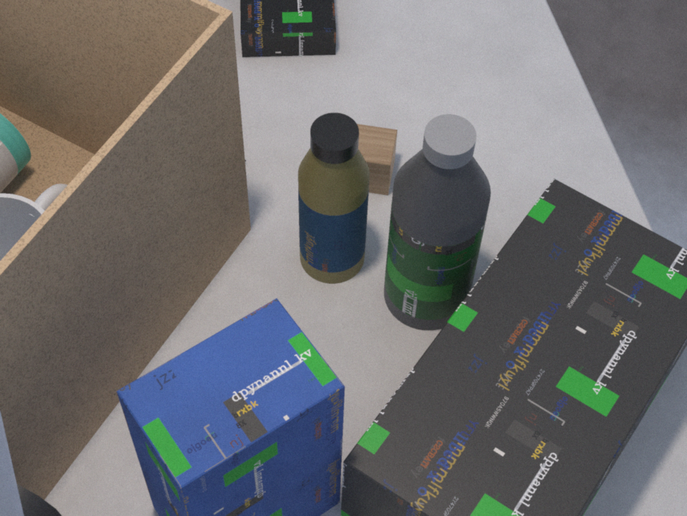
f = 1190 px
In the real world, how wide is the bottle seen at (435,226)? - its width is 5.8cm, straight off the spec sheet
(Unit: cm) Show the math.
True size = 5.8 cm (your figure)
No estimate is needed, so the answer is 5.8 cm.
